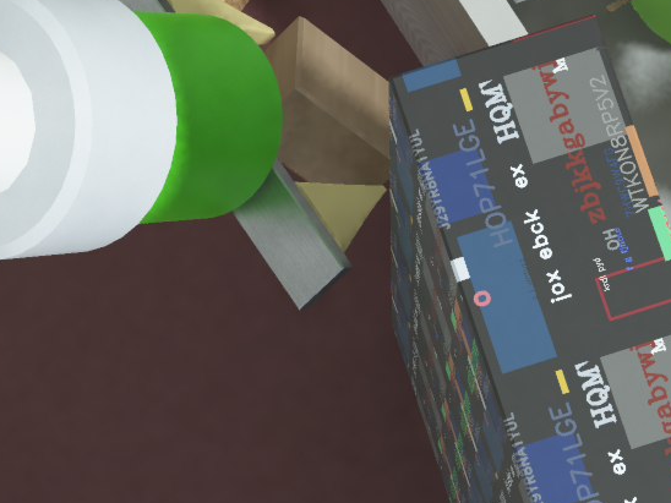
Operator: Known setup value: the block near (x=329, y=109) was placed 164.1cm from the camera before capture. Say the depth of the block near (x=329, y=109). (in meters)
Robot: 1.641 m
